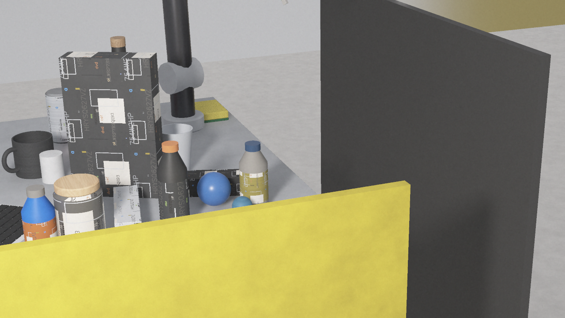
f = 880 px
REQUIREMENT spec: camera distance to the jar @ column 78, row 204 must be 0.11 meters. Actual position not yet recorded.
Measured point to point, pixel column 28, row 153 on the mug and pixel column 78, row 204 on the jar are 0.43 meters apart.
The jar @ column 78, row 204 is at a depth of 1.49 meters.
